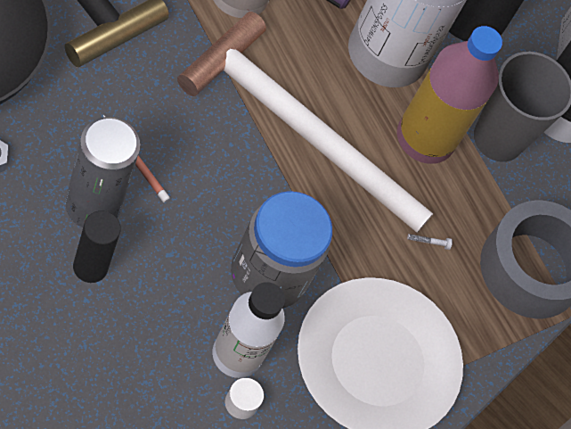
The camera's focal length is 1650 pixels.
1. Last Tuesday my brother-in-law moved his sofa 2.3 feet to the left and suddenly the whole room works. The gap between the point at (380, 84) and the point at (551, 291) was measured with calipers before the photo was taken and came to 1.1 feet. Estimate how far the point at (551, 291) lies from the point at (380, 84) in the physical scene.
1.1 feet.
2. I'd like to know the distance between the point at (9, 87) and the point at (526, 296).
2.1 feet.
